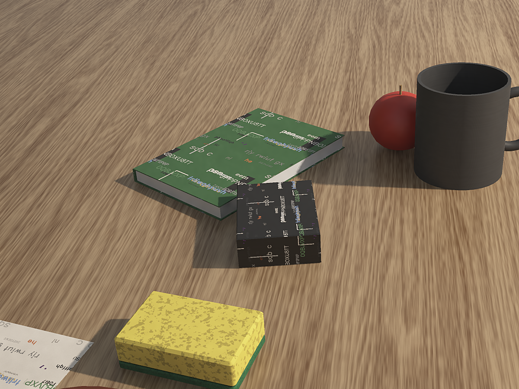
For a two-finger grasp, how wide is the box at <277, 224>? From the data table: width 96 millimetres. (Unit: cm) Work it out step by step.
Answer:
Physical size = 9.6 cm (from the question)
There's nothing to calculate: the width is 9.6 cm.
